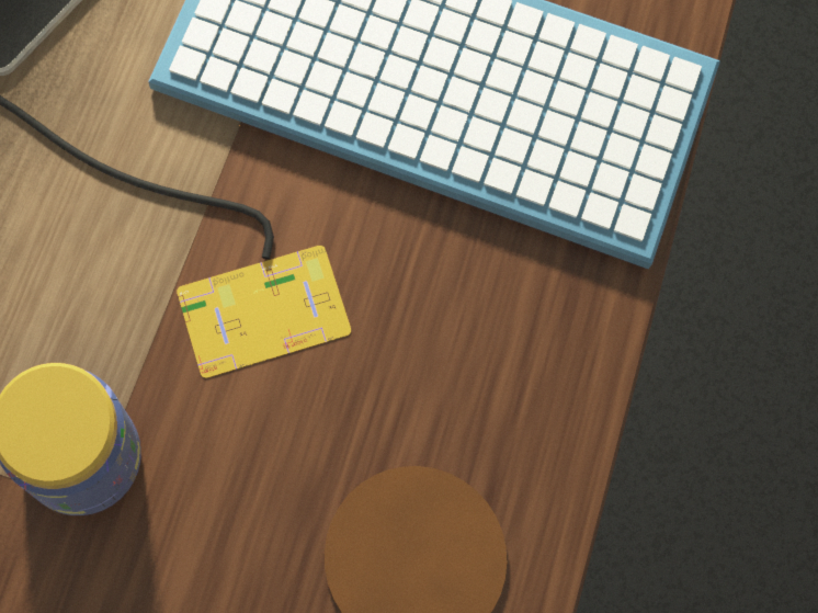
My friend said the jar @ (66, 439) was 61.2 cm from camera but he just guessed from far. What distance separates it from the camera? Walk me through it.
Actual size: about 6.1 cm
Opposite edges: (19, 485), (112, 393)
Apparent size = sqrt((112 - 19)^2 + (485 - 393)^2) = 131 px
Focal length: about 1560 px
Distance from the camera = focal length * actual size / apparent size = 1560 * 6.1 / 131 = 72.6 cm
